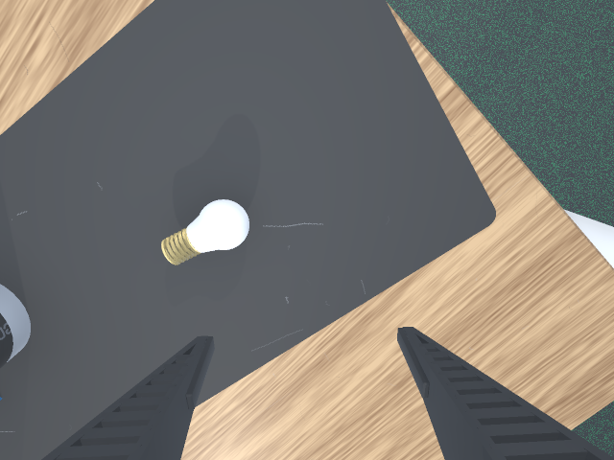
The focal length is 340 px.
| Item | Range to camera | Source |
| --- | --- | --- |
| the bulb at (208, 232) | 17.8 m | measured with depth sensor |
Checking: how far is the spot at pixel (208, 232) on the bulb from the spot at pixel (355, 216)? around 8.6 centimeters
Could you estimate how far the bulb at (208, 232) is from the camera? That 17.8 m doesn't fit this picture. I'd estimate 17.8 centimeters.
